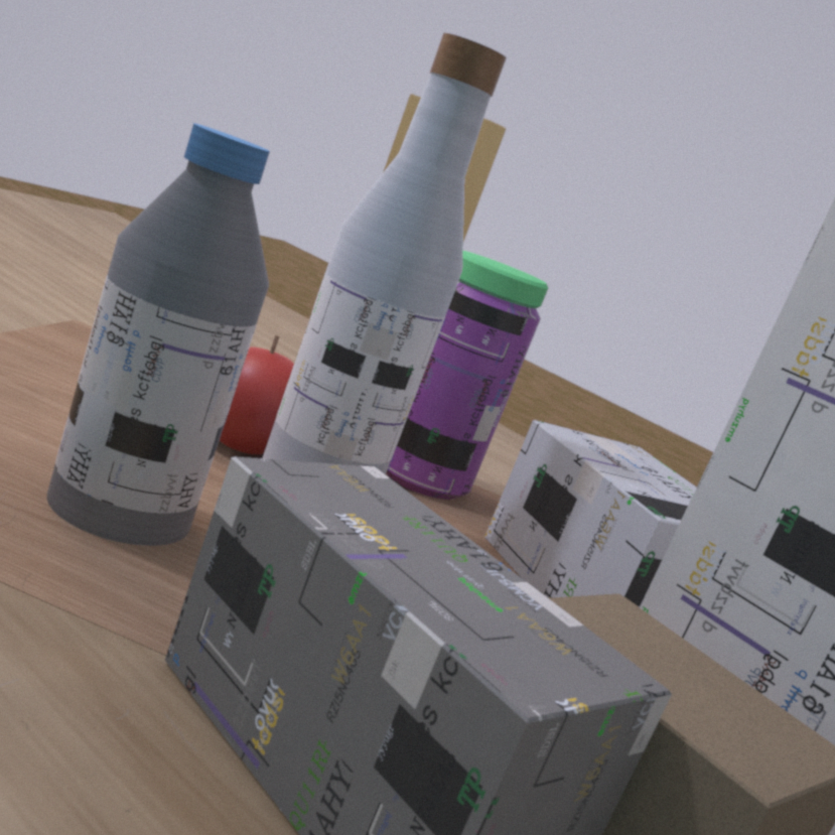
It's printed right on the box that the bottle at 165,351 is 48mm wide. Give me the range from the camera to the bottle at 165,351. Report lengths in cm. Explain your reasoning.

True span = 4.8 cm (your figure)
Edge pixels: (96, 313), (244, 360)
Apparent span = √((244 - 96)² + (360 - 313)²) = 155 px
Focal length ≈ 990 px
Depth = focal length · true span / apparent span = 990 · 4.8 / 155 = 30.7 cm
